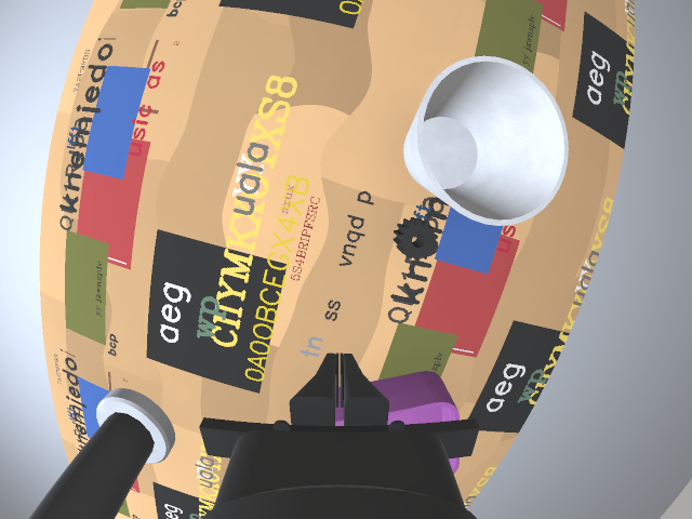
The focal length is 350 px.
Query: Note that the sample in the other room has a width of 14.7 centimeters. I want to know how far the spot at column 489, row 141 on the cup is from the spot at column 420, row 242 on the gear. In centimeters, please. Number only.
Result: 9.1
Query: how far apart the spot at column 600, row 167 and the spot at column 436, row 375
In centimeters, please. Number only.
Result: 24.6
